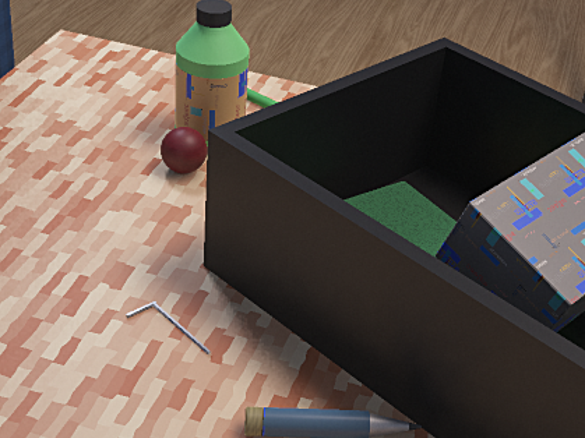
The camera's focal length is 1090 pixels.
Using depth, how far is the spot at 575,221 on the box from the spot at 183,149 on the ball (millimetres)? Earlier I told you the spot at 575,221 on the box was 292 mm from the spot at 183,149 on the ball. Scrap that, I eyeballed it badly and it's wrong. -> 355 mm
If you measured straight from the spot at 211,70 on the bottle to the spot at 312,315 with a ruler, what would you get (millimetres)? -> 264 mm
